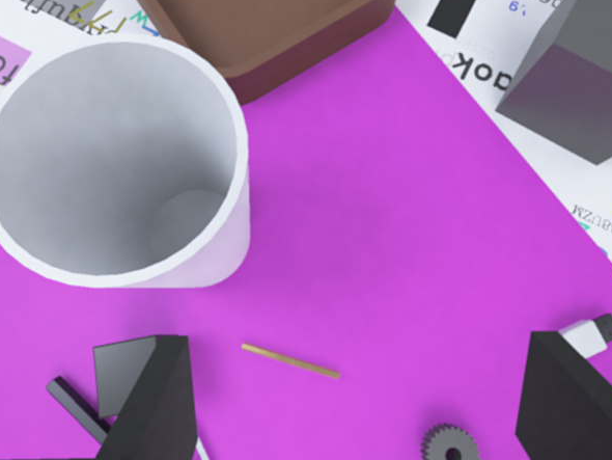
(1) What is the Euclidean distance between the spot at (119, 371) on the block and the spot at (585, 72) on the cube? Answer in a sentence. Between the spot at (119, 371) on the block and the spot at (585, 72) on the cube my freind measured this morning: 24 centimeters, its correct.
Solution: It comes to 24 centimeters.
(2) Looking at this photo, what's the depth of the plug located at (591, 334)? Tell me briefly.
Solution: 22.6 centimeters from the camera.
